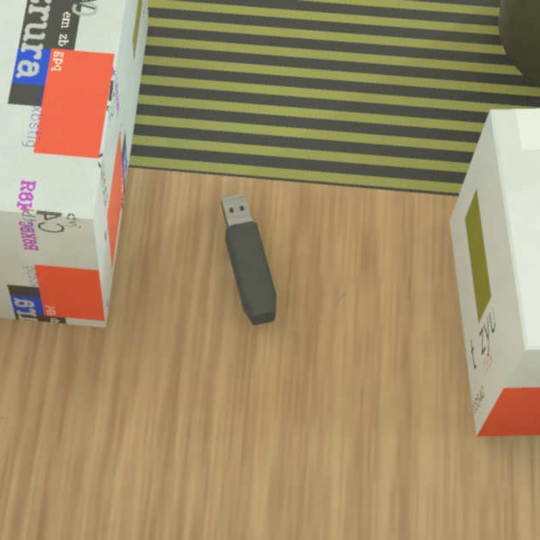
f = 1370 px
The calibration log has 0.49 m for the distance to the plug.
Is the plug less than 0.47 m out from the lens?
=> Nope
